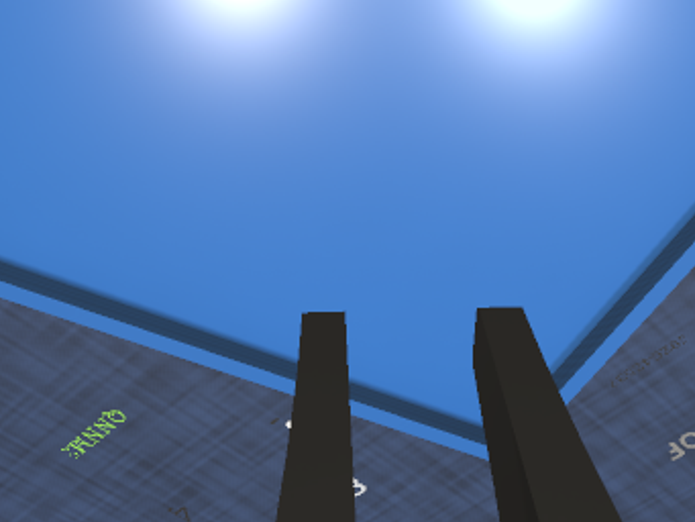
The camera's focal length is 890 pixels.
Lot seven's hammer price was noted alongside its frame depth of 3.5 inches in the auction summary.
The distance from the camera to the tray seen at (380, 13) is 7.9 inches.
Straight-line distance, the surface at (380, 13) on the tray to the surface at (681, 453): 7.5 inches.
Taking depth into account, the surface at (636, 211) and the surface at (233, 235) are 4.2 inches apart.
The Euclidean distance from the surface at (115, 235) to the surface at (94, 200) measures 0.5 inches.
